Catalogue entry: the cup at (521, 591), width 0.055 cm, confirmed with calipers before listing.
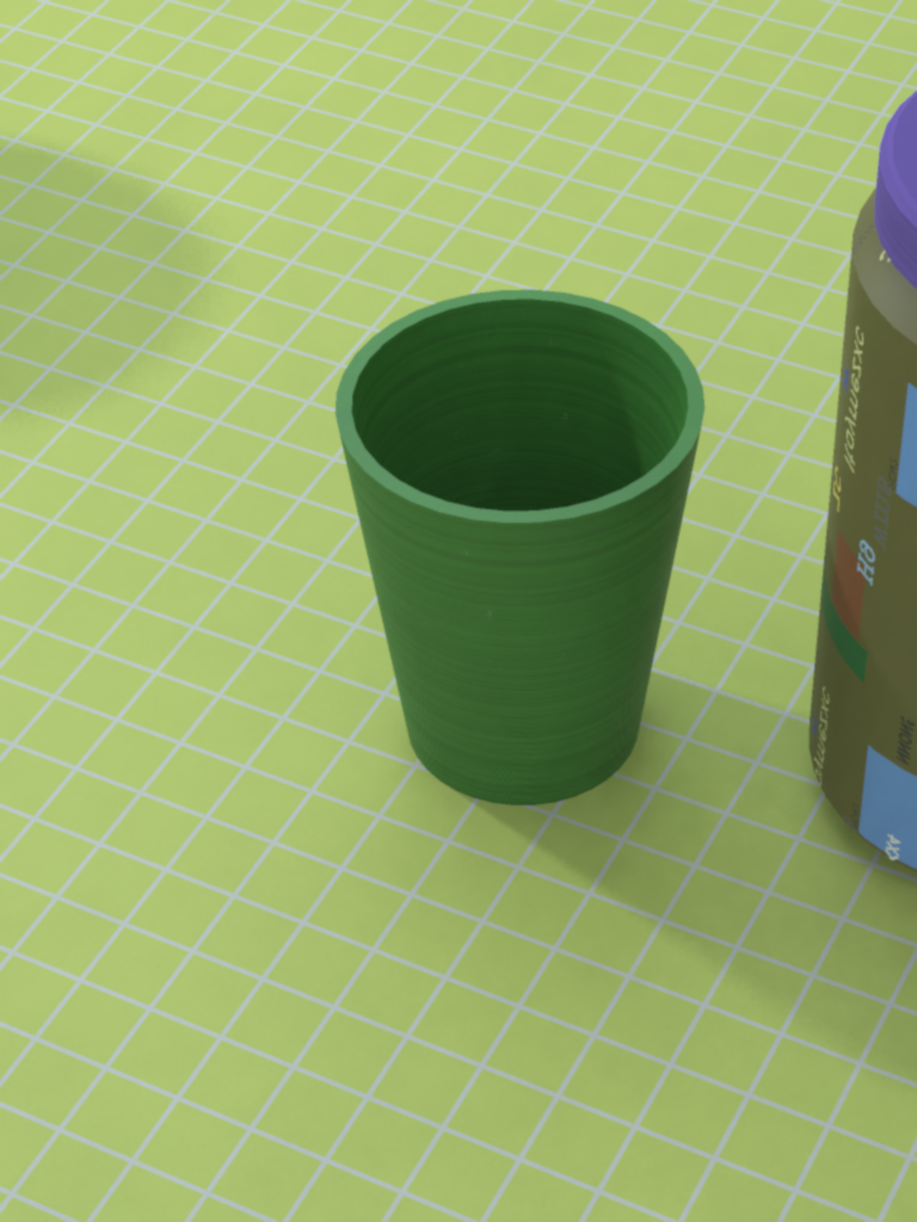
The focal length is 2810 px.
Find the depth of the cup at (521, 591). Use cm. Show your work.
0.055 cm can't be right, so I'll go by the picture.
Actual size ≈ 6.0 cm
Opposite edges: (357, 512), (670, 576)
Size in the image = √((670 − 357)² + (576 − 512)²) = 319 px
Depth = focal length × actual size / size in the image = 2810 × 6.0 / 319 = 52.9 cm
